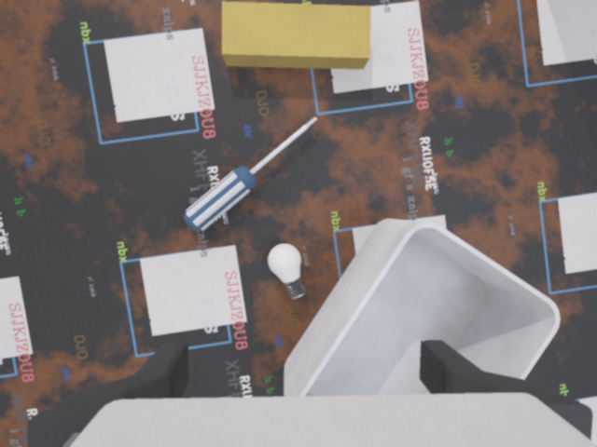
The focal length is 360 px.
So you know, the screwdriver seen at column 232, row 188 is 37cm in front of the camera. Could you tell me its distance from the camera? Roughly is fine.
37cm
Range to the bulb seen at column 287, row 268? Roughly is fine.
37cm
